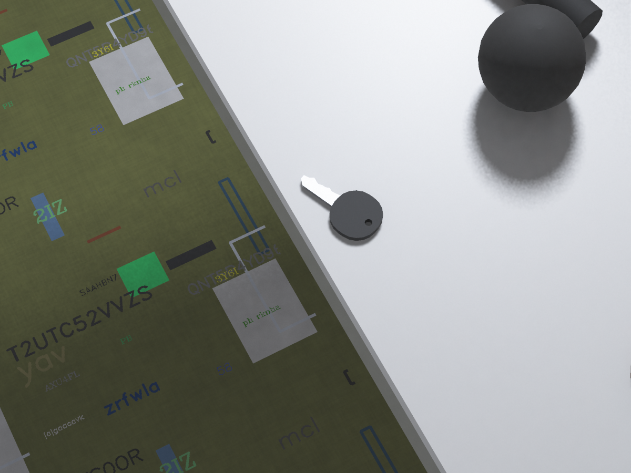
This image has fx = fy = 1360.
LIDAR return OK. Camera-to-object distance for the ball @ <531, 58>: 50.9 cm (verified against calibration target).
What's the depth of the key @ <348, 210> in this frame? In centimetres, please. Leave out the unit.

52

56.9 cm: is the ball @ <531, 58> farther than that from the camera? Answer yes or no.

no

